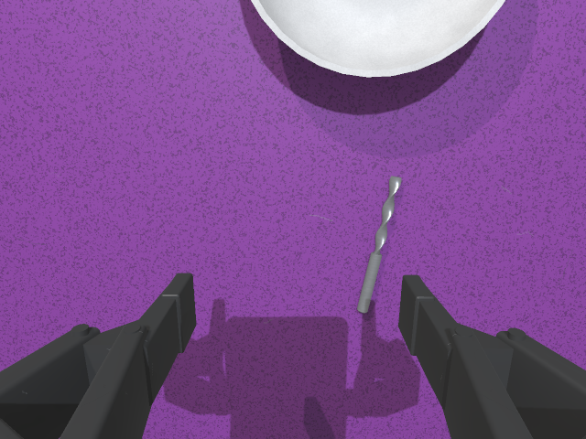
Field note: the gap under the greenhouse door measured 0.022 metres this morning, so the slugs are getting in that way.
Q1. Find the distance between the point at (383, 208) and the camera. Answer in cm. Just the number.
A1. 22.8

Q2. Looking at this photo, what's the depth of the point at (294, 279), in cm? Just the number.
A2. 24.4

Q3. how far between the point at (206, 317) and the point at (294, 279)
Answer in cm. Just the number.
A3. 6.2

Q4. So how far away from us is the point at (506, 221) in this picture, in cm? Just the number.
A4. 23.1

